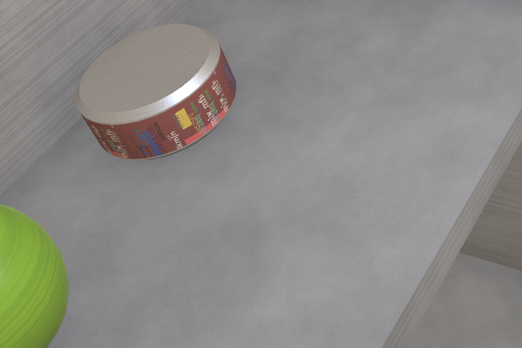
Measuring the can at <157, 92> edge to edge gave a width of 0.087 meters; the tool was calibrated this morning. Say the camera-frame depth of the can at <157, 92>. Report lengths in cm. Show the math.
Physical size: about 8.7 cm (given)
Edges: (89, 127), (225, 58)
Size in pixels = sqrt((225 - 89)^2 + (127 - 58)^2) = 153 px
Focal length: about 760 px
Distance from the camera = focal length * physical size / size in pixels = 760 * 8.7 / 153 = 43.2 cm
